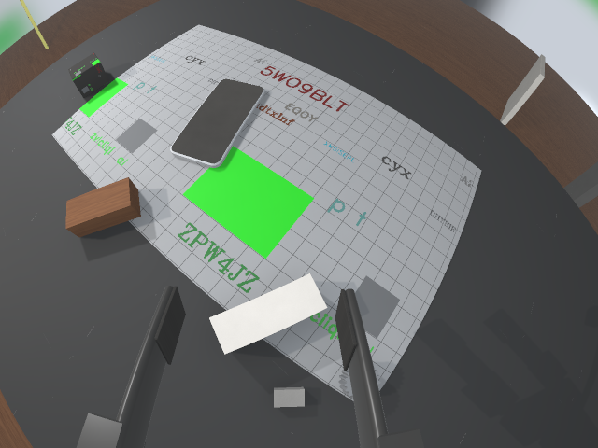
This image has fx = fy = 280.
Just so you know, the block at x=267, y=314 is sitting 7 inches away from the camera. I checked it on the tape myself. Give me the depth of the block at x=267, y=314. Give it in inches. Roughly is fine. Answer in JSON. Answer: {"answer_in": 7}
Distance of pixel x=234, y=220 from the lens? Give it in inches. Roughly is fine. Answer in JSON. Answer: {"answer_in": 9}
